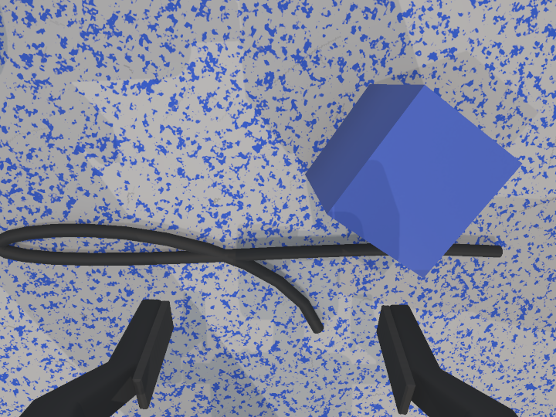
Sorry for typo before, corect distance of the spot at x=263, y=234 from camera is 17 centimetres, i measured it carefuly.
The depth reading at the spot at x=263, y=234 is 17 centimetres.
